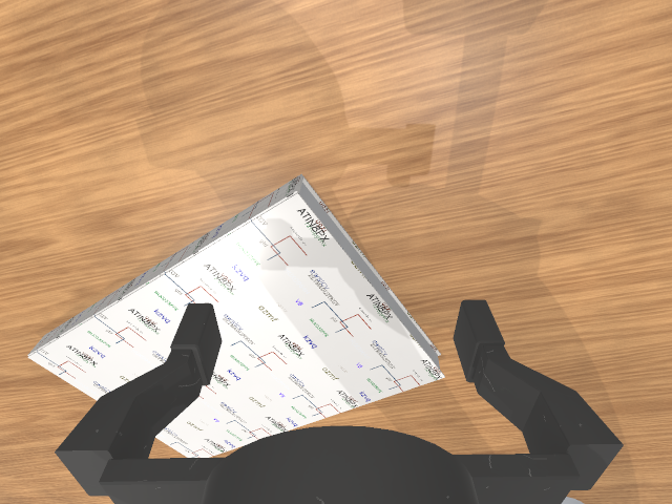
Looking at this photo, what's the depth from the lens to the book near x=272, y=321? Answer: Approx. 9.8 inches.
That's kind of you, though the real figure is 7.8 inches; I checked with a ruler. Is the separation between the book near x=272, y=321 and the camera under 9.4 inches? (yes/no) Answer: Yes.
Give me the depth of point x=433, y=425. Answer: Approx. 10.6 inches.
